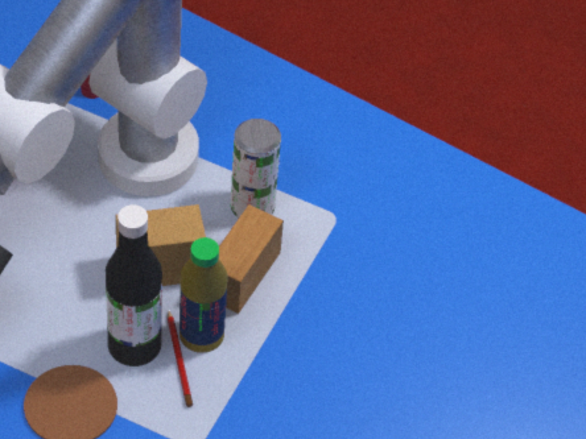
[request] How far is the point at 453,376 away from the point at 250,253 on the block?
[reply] 0.27 meters.
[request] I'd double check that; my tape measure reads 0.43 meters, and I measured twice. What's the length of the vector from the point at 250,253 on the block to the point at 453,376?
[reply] 0.43 meters.
